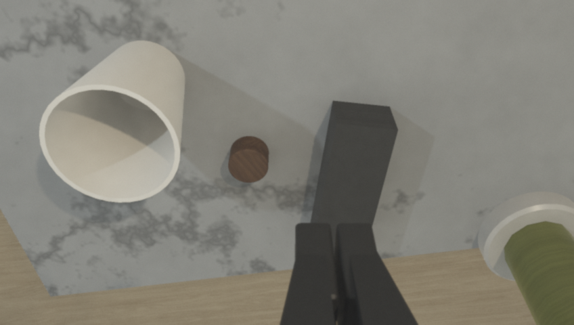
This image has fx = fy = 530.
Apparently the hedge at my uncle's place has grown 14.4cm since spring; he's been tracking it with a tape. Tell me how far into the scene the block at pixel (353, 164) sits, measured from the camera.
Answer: 39.1cm
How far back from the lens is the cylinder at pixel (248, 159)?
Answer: 40.5cm
